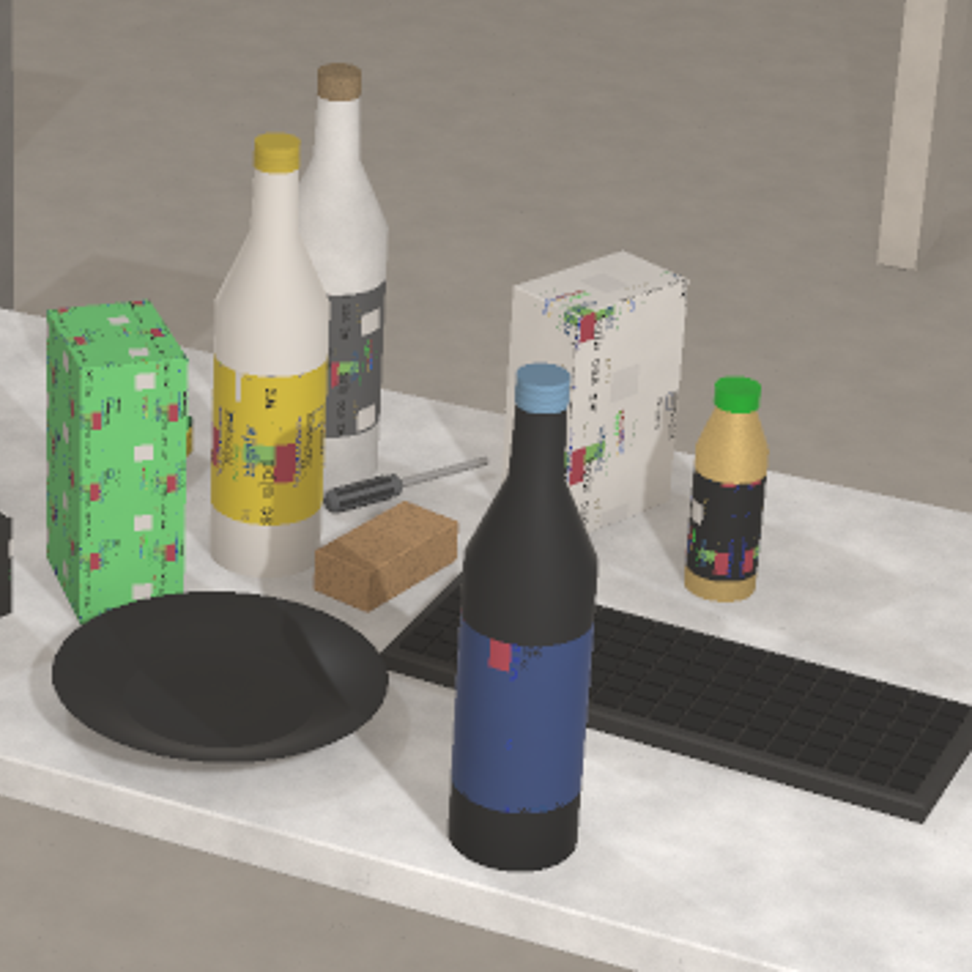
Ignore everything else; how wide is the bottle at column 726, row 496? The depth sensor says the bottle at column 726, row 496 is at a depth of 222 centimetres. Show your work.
Depth ≈ 222.0 cm (your figure)
Endpoints: (694, 485), (763, 492)
Apparent span = √((763 − 694)² + (492 − 485)²) = 69 px
Focal length ≈ 3370 px
Actual span = depth × apparent span ÷ focal length = 222.0 × 69 ÷ 3370 = 4.5 cm
